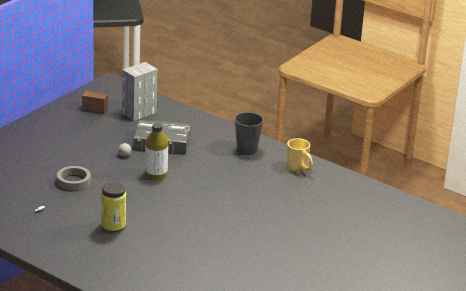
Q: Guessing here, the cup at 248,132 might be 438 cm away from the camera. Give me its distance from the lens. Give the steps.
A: True size: about 13.2 cm
Endpoints: (249, 112), (249, 154)
Size in the image = 154 - 112 = 42 px
Focal length: about 1390 px
Depth = focal length * true size / size in the image = 1390 * 13.2 / 42 = 436.9 cm
